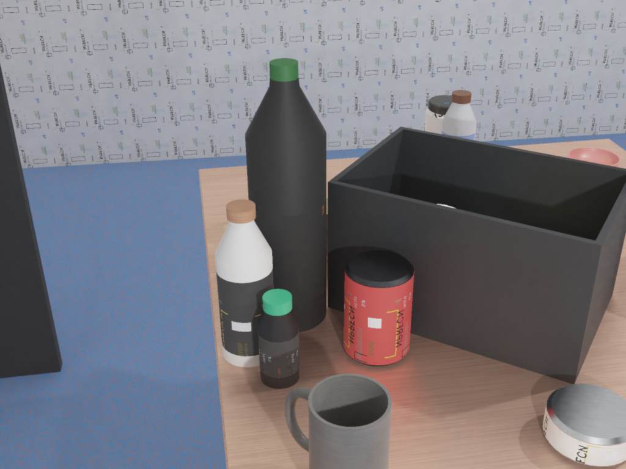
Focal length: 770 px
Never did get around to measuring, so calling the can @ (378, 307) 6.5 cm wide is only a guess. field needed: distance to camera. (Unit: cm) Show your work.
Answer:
True size ≈ 7.1 cm
Endpoints: (344, 307), (411, 309)
Size in the image = √((411 - 344)² + (309 - 307)²) = 67 px
Distance from the camera = focal length · true size / size in the image = 770 · 7.1 / 67 = 81.6 cm
